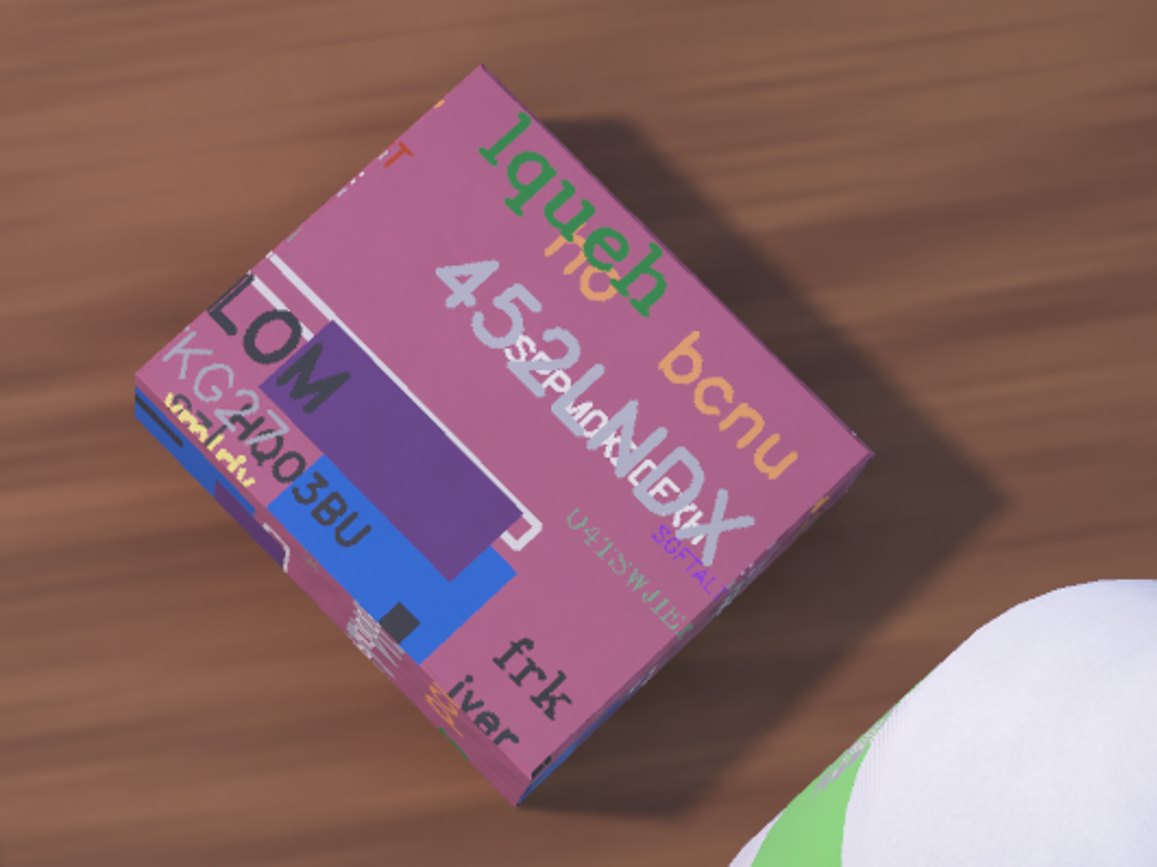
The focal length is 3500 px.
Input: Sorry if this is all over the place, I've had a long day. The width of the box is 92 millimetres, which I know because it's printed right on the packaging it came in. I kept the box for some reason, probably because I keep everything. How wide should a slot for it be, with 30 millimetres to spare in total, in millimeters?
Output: 122
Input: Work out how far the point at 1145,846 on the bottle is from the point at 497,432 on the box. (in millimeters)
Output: 203
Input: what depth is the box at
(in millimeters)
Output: 561
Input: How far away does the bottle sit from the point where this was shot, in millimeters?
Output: 375
